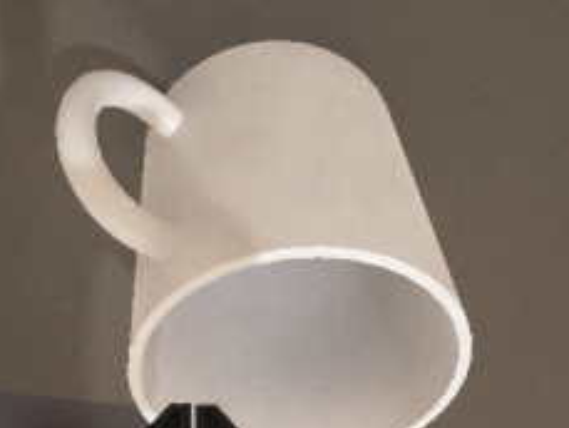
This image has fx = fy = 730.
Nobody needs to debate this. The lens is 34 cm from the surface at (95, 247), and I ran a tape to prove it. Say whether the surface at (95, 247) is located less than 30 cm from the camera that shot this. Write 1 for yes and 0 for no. 0
